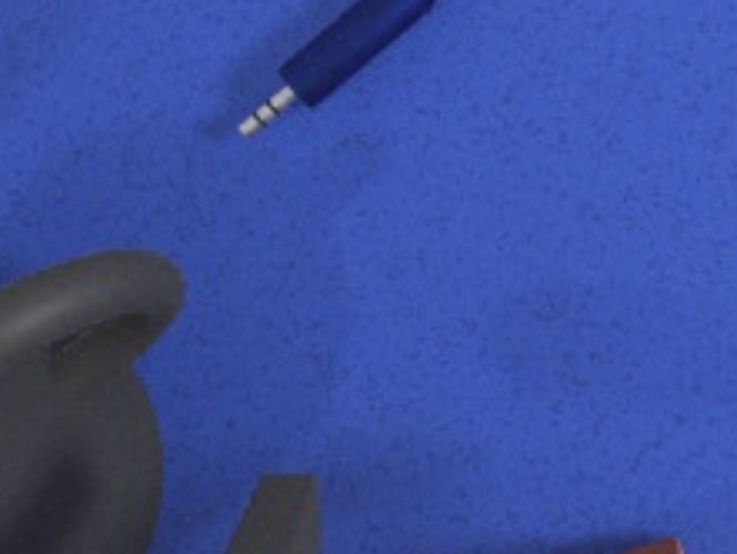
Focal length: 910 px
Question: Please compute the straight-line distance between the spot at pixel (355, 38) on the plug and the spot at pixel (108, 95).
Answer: 5.8 centimetres

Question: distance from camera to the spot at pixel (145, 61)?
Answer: 19.3 centimetres

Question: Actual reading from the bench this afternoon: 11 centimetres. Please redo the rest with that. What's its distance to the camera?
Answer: 11 centimetres

